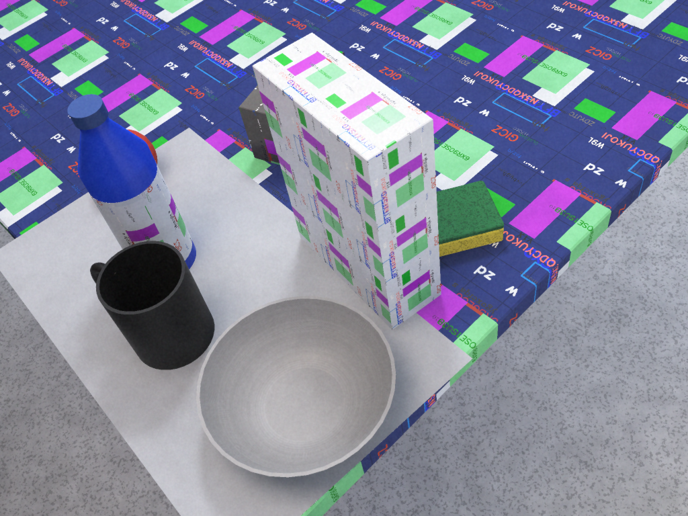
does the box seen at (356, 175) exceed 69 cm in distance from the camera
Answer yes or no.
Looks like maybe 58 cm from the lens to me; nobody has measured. No.
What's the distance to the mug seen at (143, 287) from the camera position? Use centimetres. Estimated at 69 cm.
